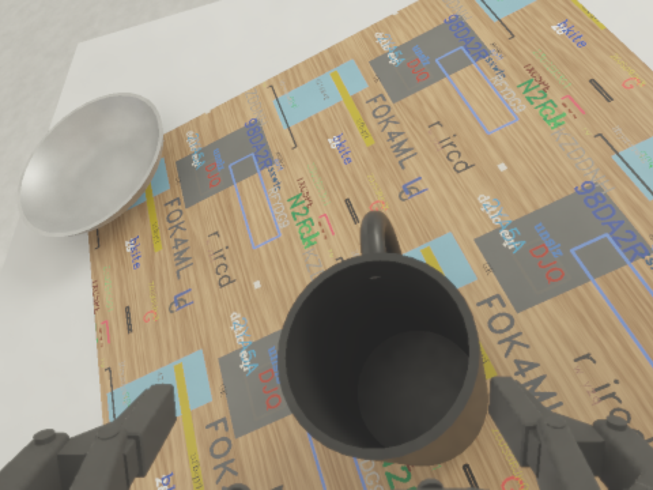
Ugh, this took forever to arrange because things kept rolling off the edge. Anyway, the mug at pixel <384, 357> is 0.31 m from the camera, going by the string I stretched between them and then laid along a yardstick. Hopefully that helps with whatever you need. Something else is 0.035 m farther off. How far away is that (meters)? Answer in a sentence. Going by the figure you gave, it's 0.345 m.
